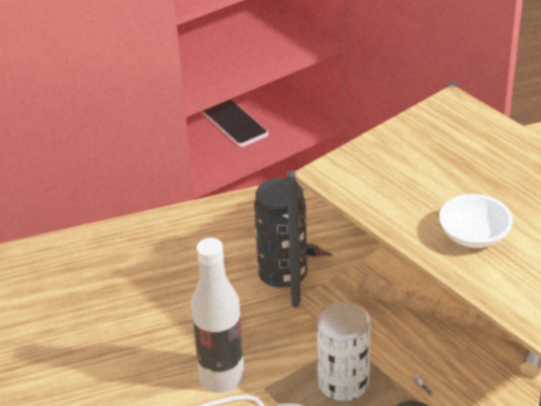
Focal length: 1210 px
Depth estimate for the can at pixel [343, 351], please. 1.5 m
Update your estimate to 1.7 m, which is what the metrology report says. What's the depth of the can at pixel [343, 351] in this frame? 1.7 m
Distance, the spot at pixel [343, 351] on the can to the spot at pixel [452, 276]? 0.21 m
